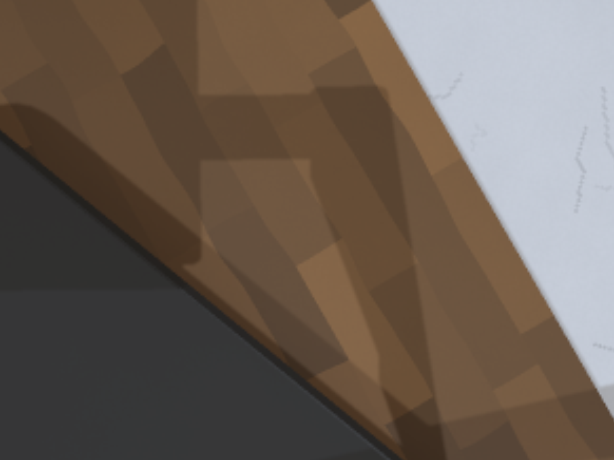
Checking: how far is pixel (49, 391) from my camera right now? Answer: Depth: 0.126 metres.
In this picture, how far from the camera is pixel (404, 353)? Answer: 0.146 metres from the camera.
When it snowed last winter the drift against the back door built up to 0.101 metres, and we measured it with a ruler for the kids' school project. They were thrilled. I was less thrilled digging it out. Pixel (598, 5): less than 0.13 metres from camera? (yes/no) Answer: No
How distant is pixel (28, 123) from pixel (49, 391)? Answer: It comes to 0.052 metres.
